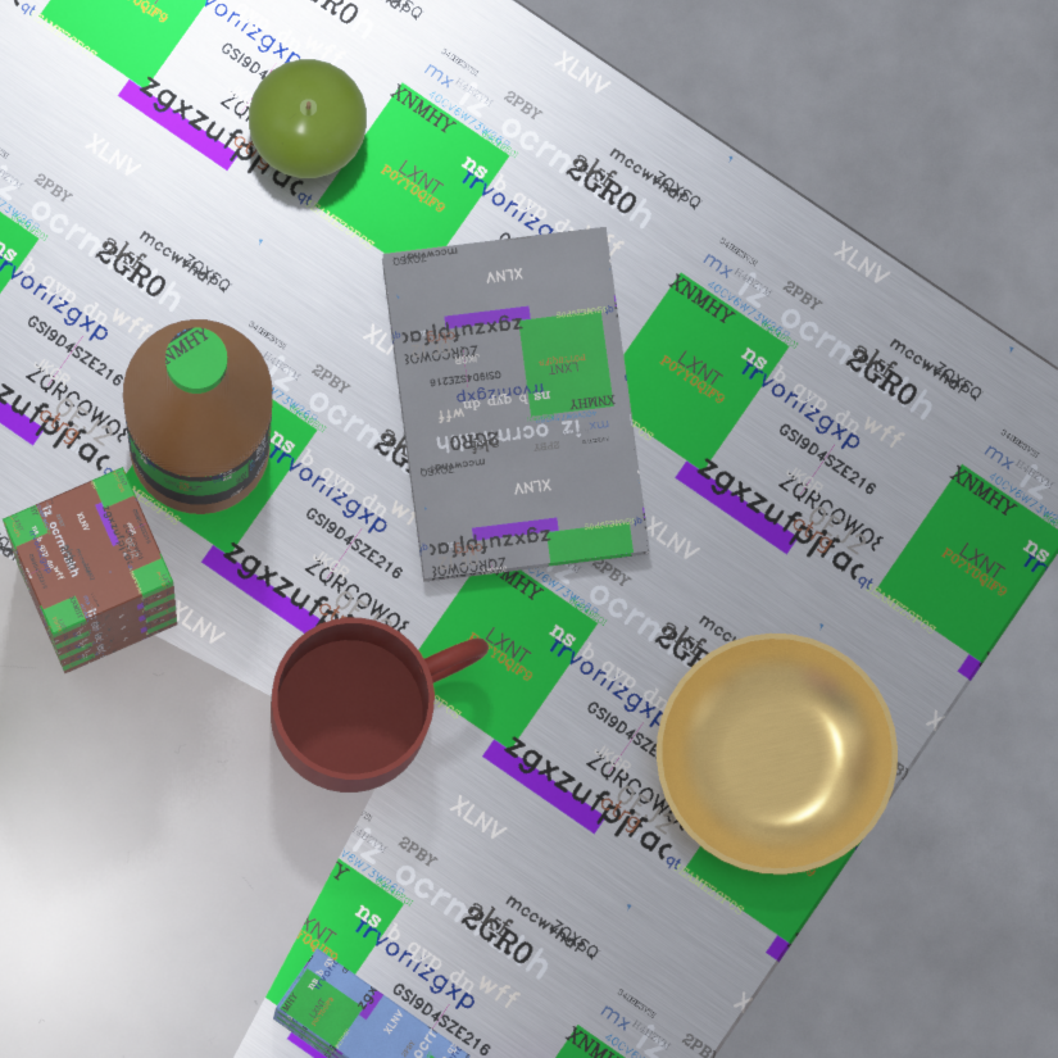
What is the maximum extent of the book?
Probably 0.18 metres.

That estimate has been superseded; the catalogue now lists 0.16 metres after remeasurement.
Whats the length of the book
0.16 metres, as you mentioned.

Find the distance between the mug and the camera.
Depth: 2.59 metres.

